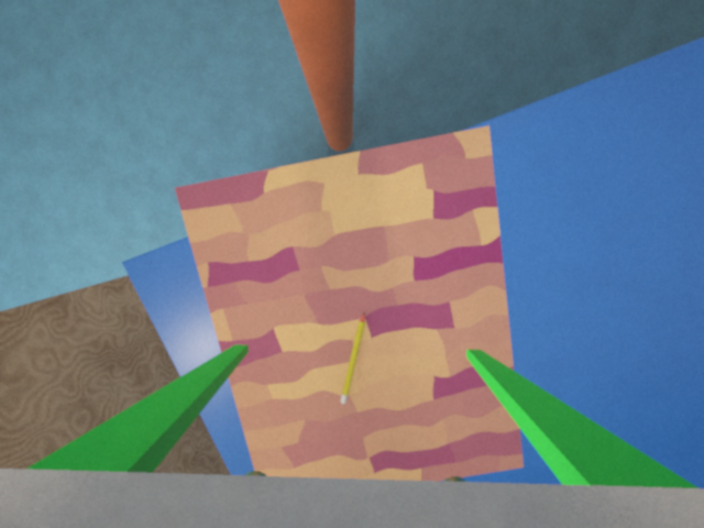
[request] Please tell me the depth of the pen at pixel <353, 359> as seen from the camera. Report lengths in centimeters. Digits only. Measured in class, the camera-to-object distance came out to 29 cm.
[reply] 29
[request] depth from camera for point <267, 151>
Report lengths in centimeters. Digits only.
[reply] 85
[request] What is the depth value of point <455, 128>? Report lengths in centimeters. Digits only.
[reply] 84
